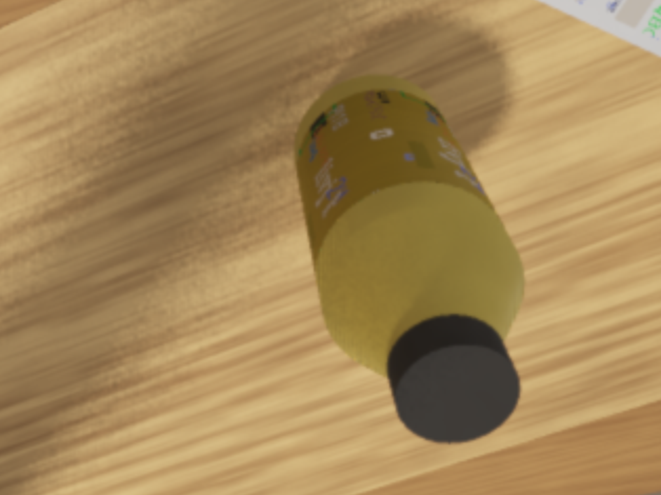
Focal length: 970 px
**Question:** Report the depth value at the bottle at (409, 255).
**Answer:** about 256 millimetres

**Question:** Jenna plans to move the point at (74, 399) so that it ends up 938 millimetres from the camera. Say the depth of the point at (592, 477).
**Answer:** about 461 millimetres

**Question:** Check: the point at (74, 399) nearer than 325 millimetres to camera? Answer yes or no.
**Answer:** no

